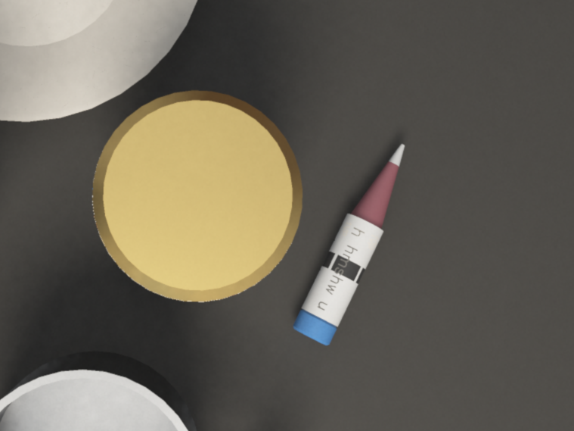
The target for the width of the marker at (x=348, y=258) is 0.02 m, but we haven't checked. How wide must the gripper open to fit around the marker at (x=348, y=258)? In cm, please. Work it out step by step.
Depth ≈ 50.1 cm
Opposite edges: (338, 232), (374, 249)
Size in the image = √((374 - 338)² + (249 - 232)²) = 40 px
Focal length ≈ 1160 px
True size = depth × size in the image / focal length = 50.1 × 40 / 1160 = 1.7 cm
